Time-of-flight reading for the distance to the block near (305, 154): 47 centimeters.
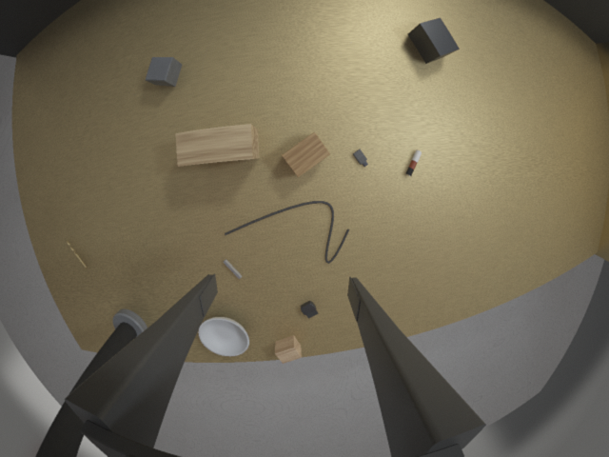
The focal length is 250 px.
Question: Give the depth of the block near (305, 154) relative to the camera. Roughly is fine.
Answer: 47 centimeters.

